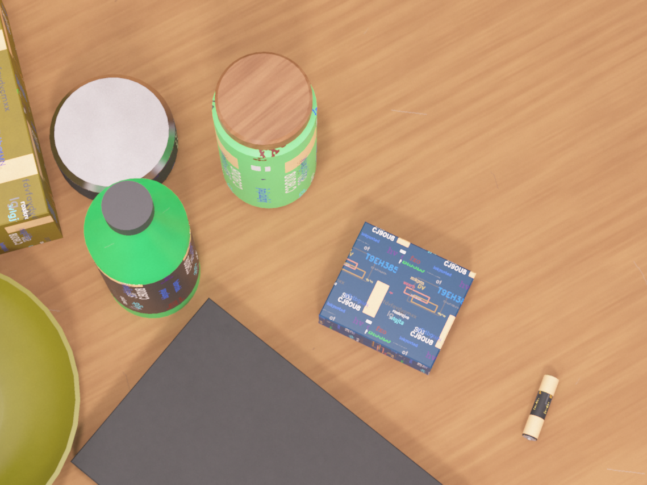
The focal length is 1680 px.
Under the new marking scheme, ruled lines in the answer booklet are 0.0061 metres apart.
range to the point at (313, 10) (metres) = 1.194
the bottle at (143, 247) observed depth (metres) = 1.004
